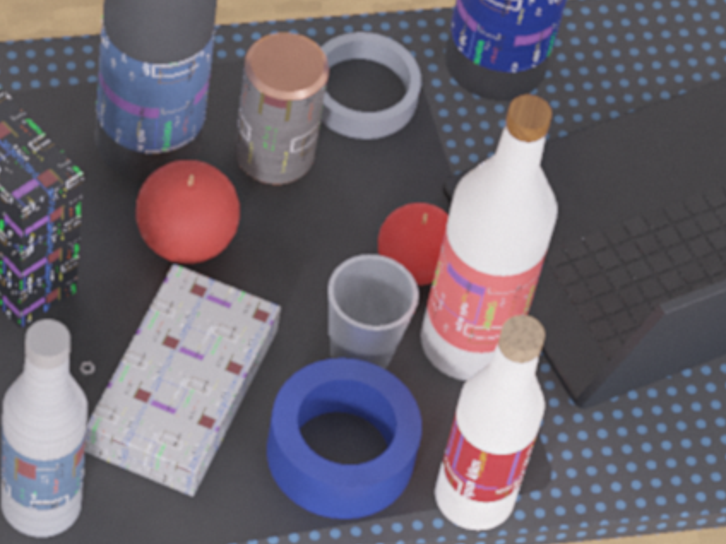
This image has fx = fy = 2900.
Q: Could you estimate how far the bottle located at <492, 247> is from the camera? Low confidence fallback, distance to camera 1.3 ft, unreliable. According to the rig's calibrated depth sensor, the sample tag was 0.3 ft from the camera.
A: 7 ft
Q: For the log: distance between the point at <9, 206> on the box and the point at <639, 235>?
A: 1.8 ft
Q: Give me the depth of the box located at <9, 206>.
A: 7 ft
